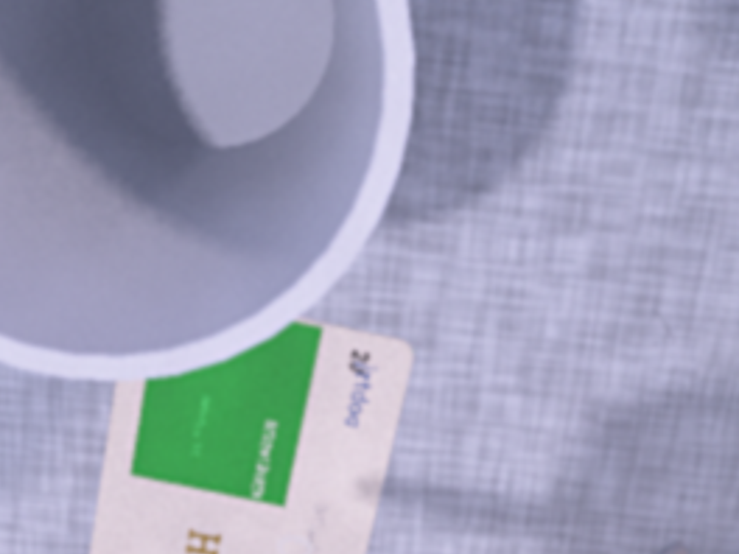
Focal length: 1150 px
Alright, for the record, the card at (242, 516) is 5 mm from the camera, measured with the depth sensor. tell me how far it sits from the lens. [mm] 5 mm can't be right. It looks like about 227 mm.
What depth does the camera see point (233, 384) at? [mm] 219 mm
